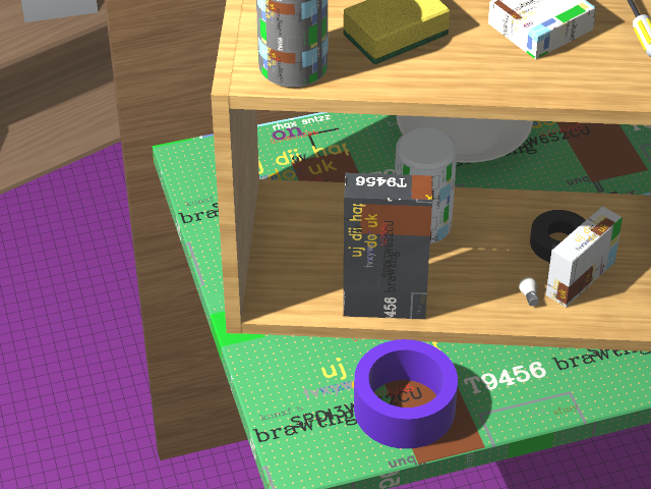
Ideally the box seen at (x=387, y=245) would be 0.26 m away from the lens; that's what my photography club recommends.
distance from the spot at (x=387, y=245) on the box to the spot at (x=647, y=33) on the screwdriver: 0.34 m
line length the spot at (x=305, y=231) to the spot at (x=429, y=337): 0.2 m
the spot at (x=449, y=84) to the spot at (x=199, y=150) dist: 0.51 m
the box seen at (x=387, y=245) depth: 1.75 m
